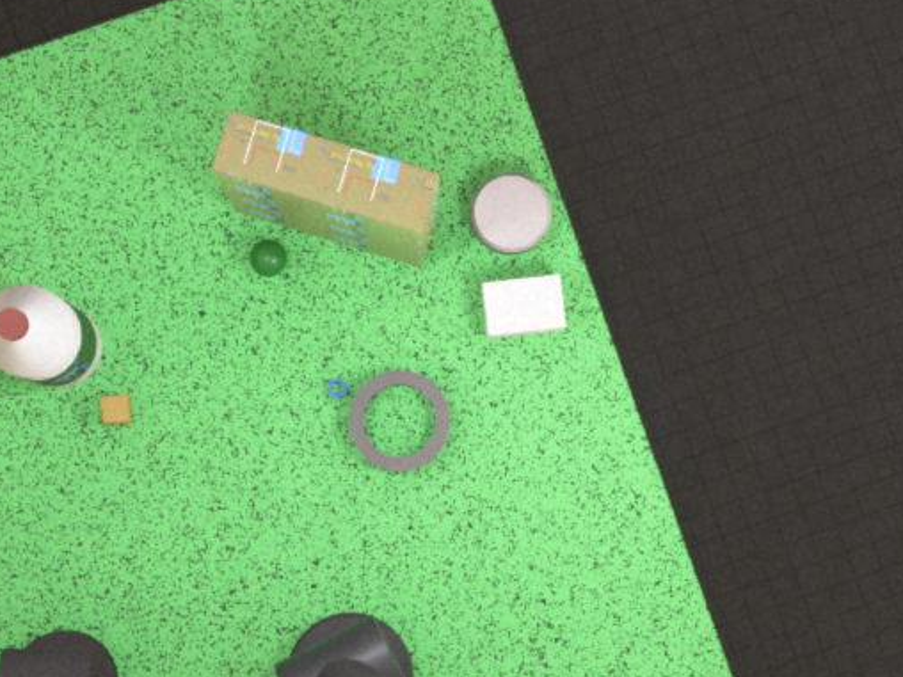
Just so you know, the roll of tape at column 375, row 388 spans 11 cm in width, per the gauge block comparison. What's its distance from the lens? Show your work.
Physical size ≈ 11.0 cm (as stated)
Endpoints: (349, 421), (448, 421)
Size in pixels = 448 − 349 = 99 px
Focal length ≈ 2400 px
Distance from the camera = focal length × physical size ÷ size in pixels = 2400 × 11.0 ÷ 99 = 266.7 cm
